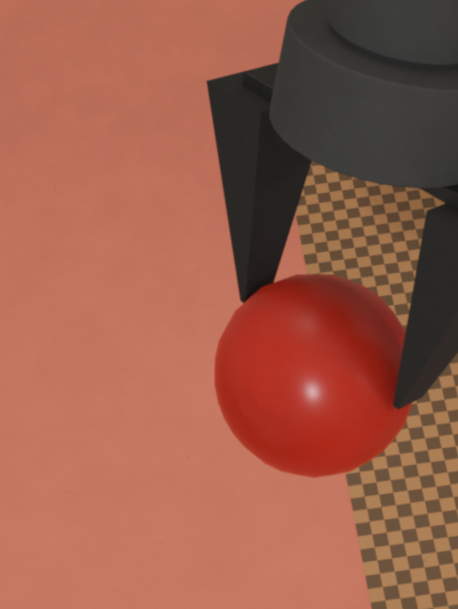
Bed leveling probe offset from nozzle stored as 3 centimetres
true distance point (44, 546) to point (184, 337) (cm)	17
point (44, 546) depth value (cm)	87
